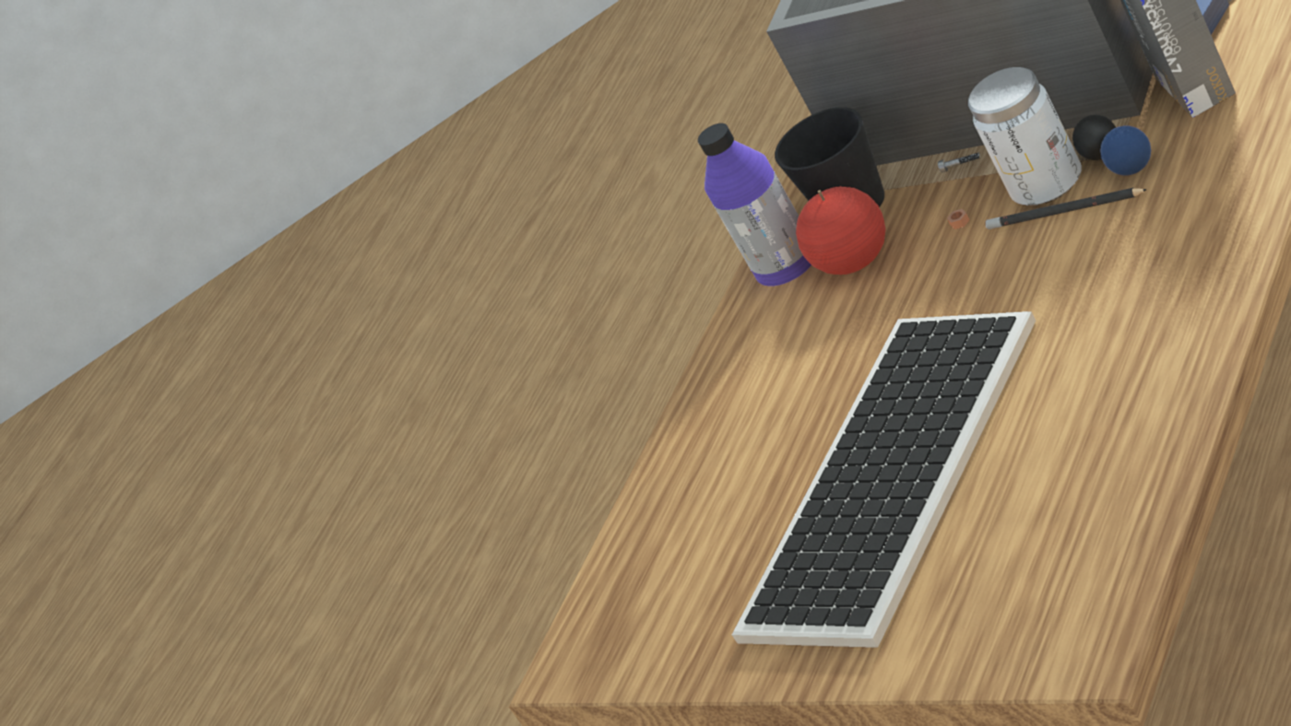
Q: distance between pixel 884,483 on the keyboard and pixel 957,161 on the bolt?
43 cm

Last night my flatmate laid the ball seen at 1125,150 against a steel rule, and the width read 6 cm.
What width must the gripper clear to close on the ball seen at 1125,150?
6 cm

